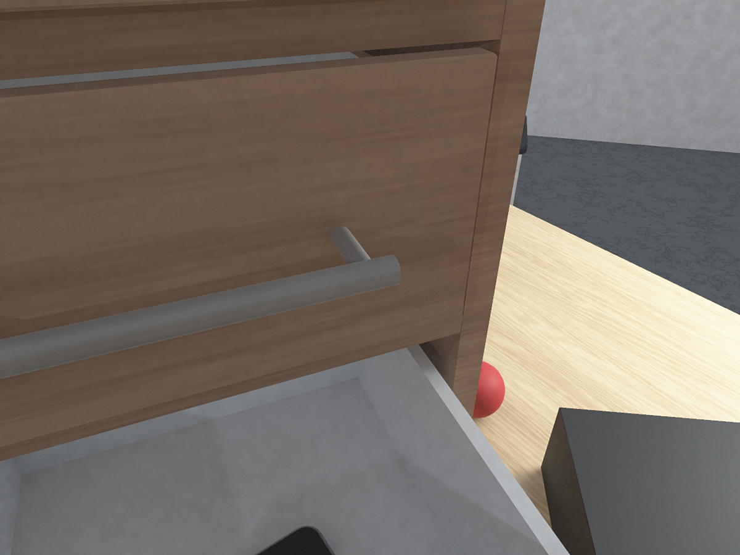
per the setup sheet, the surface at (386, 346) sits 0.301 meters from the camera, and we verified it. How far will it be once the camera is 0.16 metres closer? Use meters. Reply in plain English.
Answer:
That comes to 0.141 metres.
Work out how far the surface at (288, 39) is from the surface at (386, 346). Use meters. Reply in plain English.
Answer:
Straight line: 0.17 metres.
